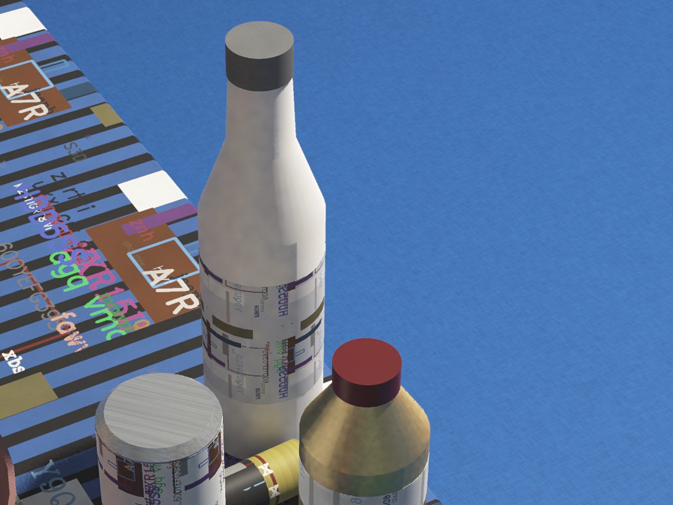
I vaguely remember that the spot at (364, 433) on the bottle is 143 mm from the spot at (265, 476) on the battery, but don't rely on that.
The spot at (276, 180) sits 858 mm from the camera.
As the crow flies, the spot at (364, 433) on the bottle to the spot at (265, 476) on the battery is 109 mm.
